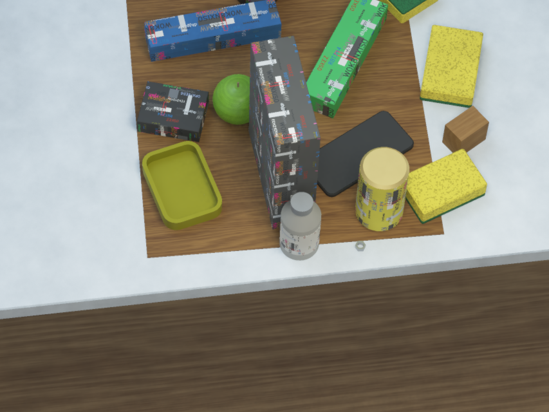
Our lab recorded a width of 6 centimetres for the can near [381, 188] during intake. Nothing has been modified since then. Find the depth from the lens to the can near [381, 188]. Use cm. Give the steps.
True size ≈ 6.0 cm (given)
Opposite edges: (358, 186), (405, 191)
Size in pixels = √((405 − 358)² + (191 − 186)²) = 47 px
Focal length ≈ 2070 px
Distance = focal length × true size / size in pixels = 2070 × 6.0 / 47 = 264.3 cm
